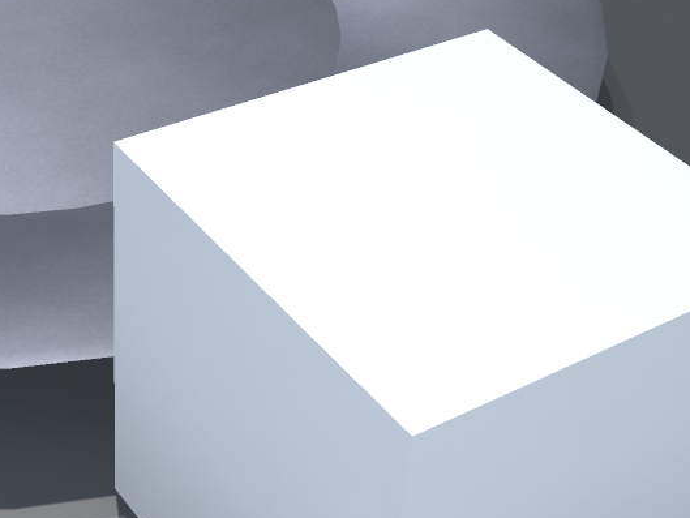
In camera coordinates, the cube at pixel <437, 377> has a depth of 6.1 inches.
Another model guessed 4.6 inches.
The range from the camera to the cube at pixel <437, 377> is 6.1 inches.
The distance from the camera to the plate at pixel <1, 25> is 12.1 inches.
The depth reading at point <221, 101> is 11.5 inches.
